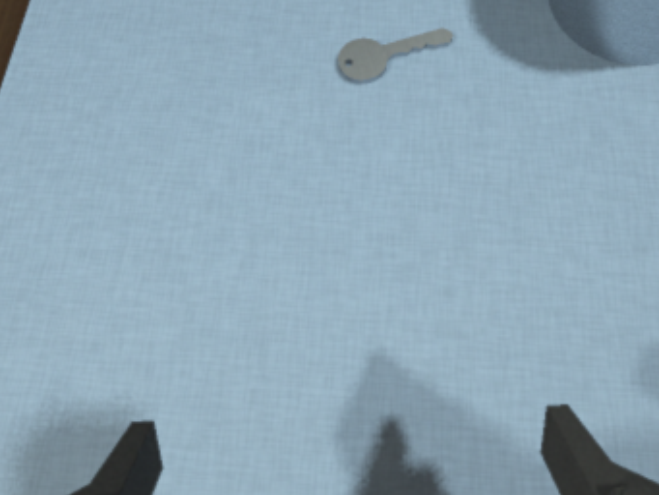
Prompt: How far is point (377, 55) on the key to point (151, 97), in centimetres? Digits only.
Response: 10.6

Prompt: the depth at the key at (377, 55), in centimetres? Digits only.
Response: 21.8

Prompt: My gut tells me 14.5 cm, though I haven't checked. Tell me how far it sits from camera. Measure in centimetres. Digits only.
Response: 21.8

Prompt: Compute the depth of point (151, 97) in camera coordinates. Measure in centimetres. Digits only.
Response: 22.8

